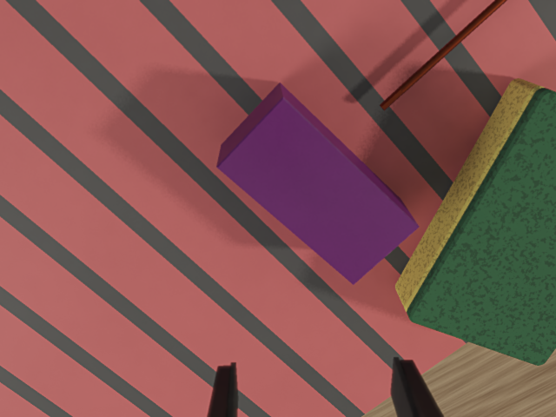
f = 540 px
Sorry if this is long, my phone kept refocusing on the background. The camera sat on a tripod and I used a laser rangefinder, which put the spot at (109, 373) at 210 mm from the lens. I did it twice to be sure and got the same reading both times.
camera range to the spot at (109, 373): 210 mm
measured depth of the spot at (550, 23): 166 mm
